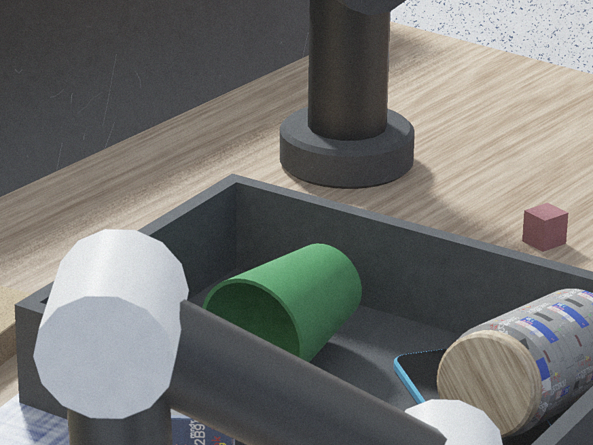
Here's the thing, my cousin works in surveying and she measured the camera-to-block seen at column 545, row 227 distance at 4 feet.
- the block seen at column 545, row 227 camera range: 4 feet
